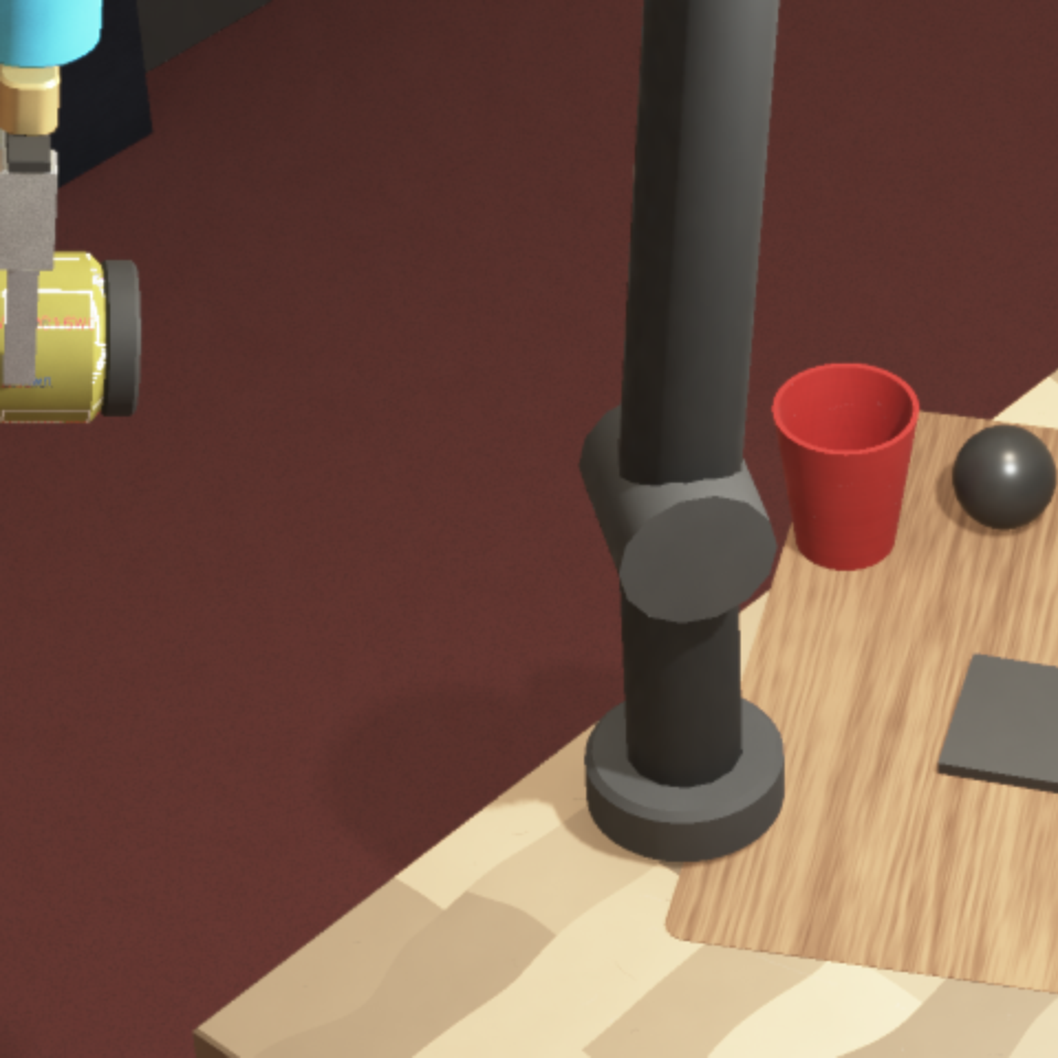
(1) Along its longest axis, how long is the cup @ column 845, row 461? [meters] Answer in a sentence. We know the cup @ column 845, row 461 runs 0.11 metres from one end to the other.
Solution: Along its longest axis, the cup @ column 845, row 461 measures 0.11 metres.
